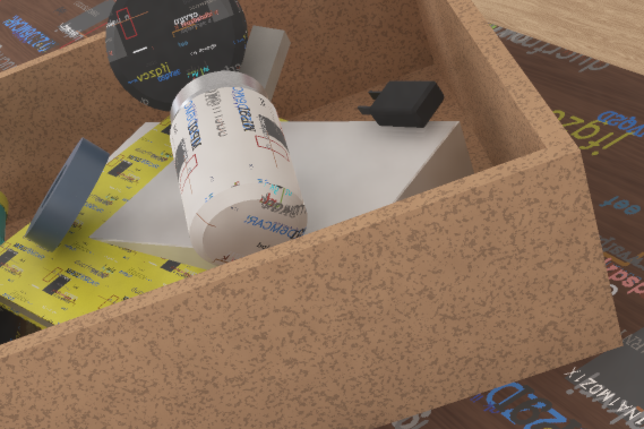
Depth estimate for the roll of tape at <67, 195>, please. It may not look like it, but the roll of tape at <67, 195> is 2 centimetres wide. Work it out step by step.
True size = 2.0 cm (from the question)
Edge pixels: (51, 185), (83, 204)
Apparent size = sqrt((83 - 51)^2 + (204 - 185)^2) = 37 px
Focal length: about 1210 px
Distance from the camera = focal length * true size / apparent size = 1210 * 2.0 / 37 = 65.4 cm
